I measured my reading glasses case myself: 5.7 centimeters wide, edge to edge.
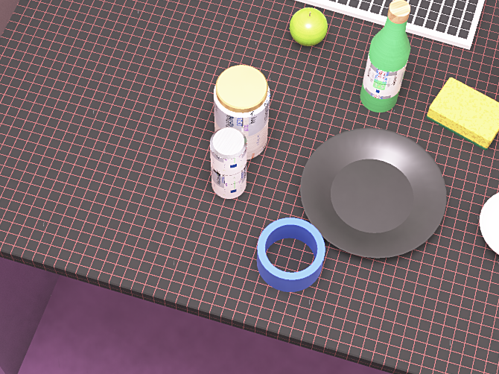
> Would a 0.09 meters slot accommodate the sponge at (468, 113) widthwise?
yes
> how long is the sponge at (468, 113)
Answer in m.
approx. 0.11 meters
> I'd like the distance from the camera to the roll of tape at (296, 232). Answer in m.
approx. 1.46 meters
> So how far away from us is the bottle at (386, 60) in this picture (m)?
approx. 1.46 meters
